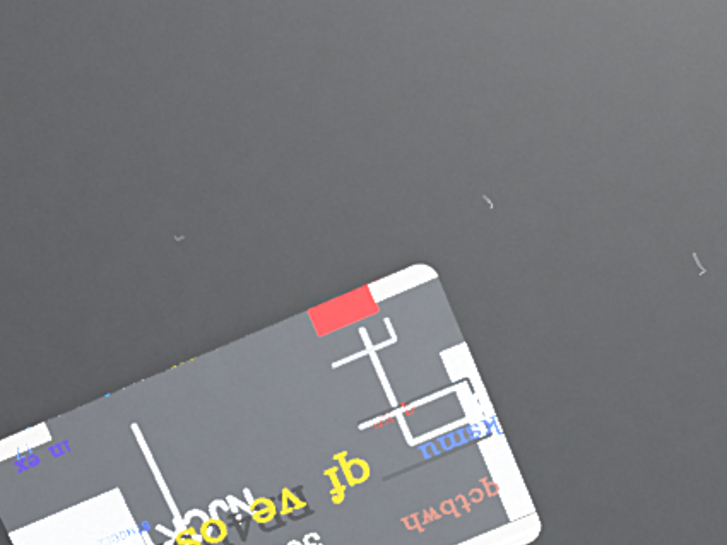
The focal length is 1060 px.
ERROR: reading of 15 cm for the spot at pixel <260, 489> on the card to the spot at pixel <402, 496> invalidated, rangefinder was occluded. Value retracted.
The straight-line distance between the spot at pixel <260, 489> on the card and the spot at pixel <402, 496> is 2.5 cm.
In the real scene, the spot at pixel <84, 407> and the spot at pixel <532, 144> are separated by 8.8 cm, point to point.
